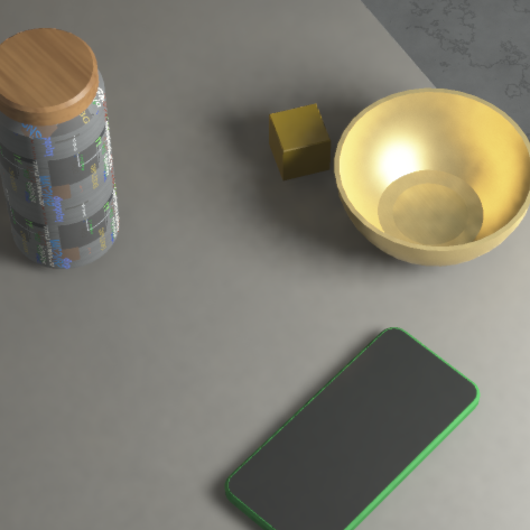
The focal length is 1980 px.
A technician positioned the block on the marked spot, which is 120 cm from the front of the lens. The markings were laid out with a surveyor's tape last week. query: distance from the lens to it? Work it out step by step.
Distance = 120.0 cm (from the question)
So the depth is 120.0 cm.
